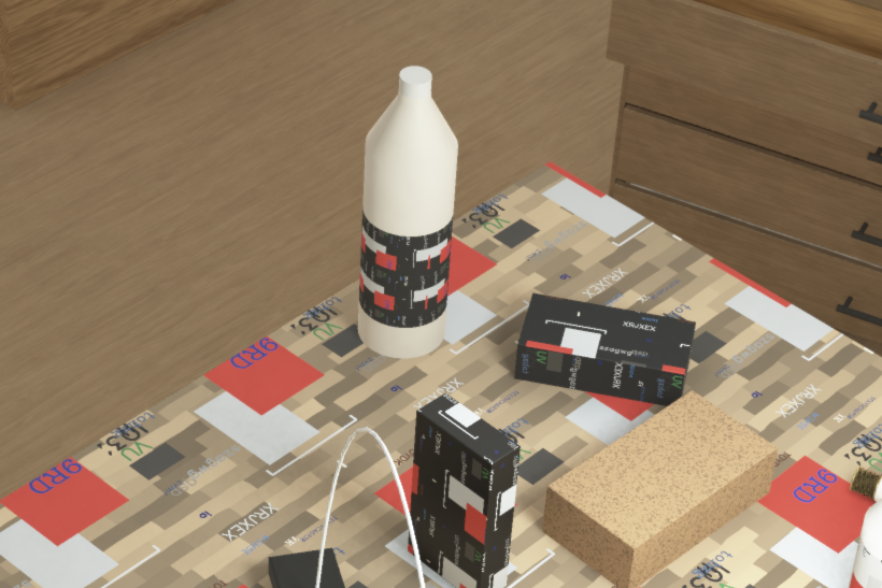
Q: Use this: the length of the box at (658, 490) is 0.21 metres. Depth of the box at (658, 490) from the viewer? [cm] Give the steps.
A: True size ≈ 21.0 cm, as given
Edge pixels: (570, 552), (745, 426)
Apparent size = √((745 − 570)² + (552 − 426)²) = 216 px
Focal length ≈ 2520 px
Distance from the camera = focal length × true size / apparent size = 2520 × 21.0 / 216 = 245.0 cm
